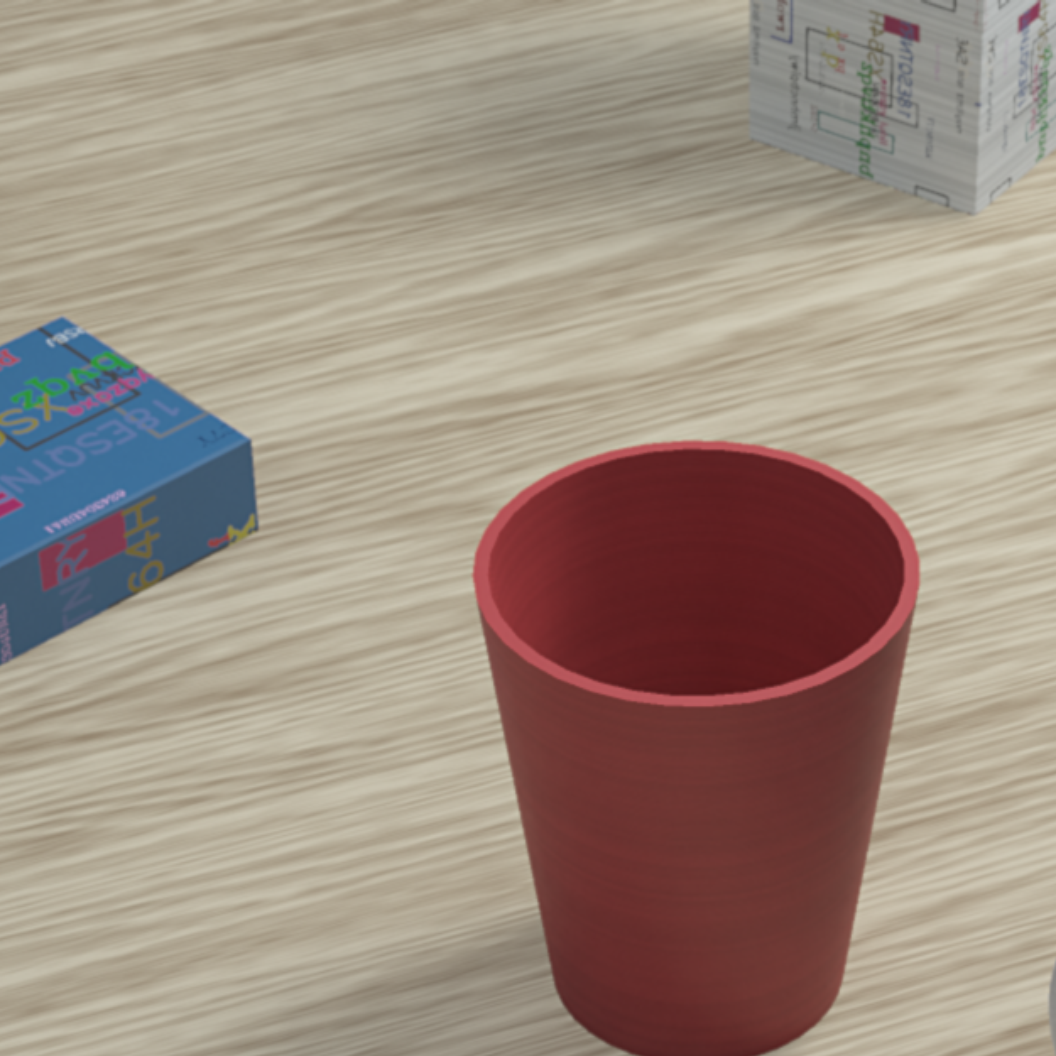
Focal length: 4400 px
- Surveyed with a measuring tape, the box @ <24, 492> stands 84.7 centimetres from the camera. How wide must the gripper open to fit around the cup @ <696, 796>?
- About 6.4 centimetres
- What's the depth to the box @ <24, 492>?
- 84.7 centimetres
